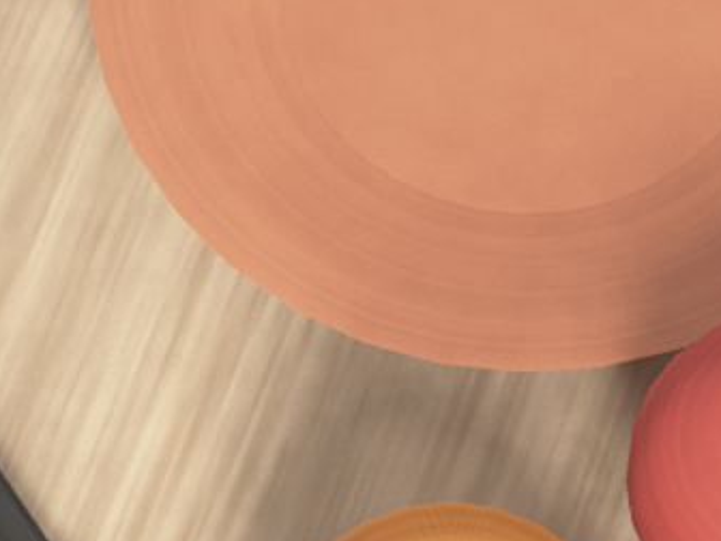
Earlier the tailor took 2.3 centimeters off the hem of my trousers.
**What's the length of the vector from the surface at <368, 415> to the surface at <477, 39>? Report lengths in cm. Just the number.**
9.9

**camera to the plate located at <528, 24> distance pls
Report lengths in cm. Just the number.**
94.8

